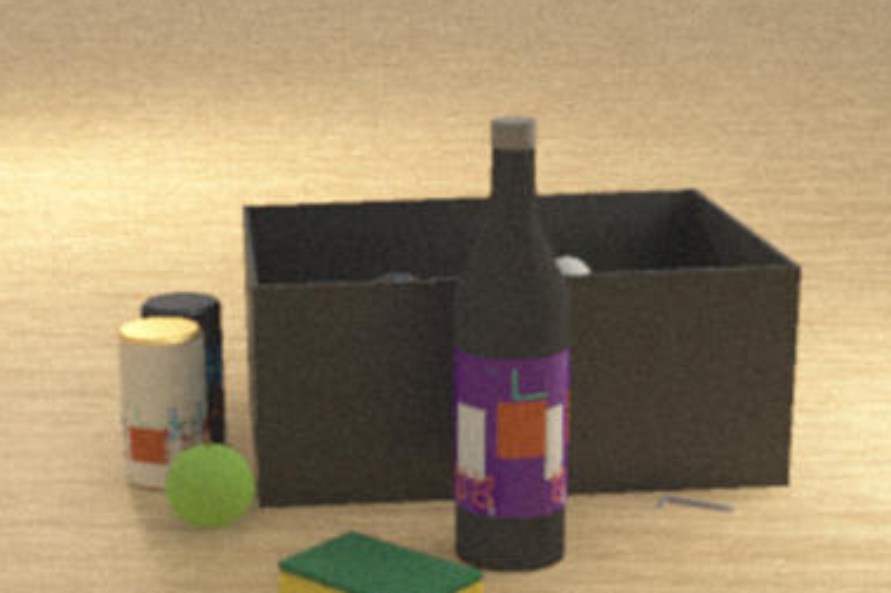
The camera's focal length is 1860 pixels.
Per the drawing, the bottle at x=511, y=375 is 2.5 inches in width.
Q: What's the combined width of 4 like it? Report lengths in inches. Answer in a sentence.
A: That would be 10 inches.
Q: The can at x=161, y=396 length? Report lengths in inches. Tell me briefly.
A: 4.4 inches.
